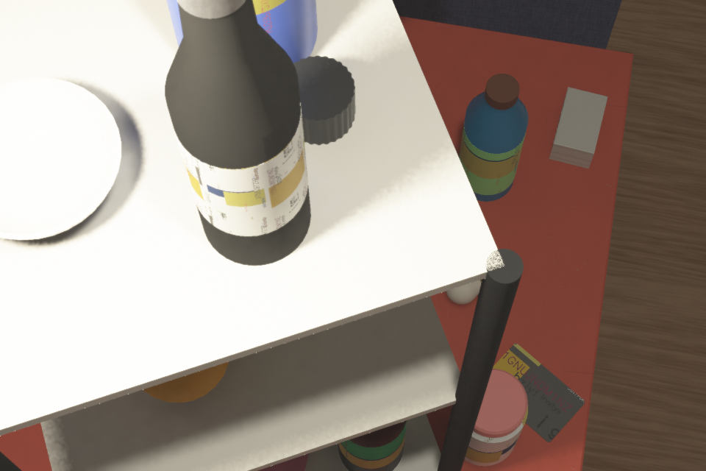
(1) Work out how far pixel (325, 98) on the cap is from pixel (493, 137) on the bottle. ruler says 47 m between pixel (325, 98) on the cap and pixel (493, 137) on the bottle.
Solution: Roughly 47 cm. The 47 m figure must have the wrong number or unit.
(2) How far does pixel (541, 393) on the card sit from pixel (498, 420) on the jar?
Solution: 14 cm.
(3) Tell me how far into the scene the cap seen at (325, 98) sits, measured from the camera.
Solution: 67 cm.
